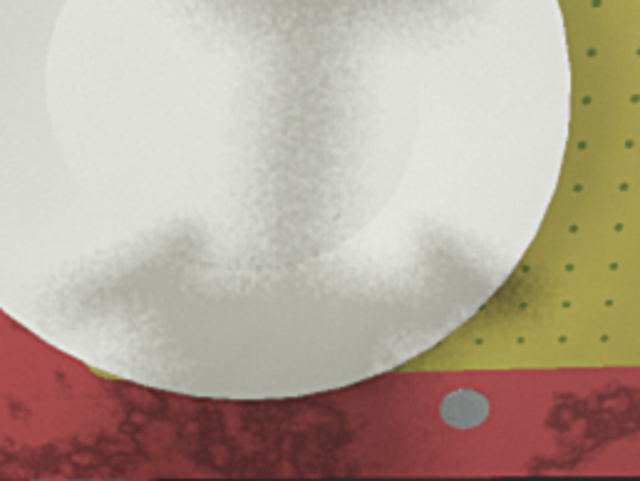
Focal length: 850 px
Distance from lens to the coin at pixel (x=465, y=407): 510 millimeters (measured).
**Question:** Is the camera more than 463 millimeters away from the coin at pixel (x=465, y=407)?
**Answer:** yes

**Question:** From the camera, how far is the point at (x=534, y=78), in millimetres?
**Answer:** 387 millimeters

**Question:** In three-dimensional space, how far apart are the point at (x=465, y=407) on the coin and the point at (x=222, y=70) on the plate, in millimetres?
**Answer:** 247 millimeters

